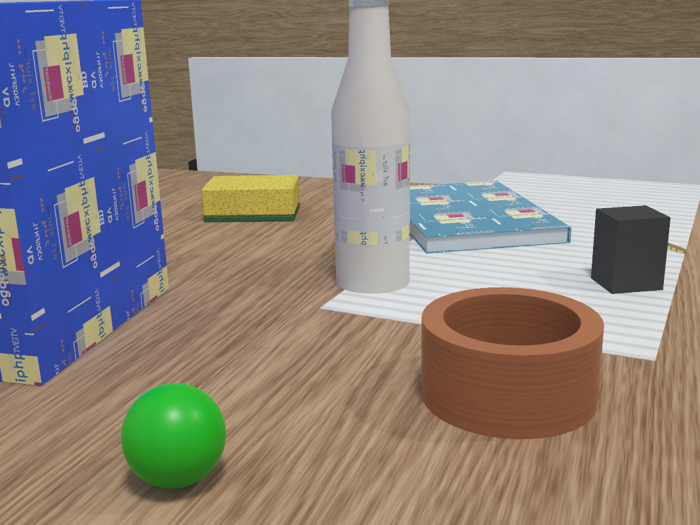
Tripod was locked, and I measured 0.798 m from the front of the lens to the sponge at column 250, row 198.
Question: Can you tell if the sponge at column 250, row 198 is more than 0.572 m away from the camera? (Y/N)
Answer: Y.

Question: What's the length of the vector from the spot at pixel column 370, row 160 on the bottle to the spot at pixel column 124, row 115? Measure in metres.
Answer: Around 0.171 m.

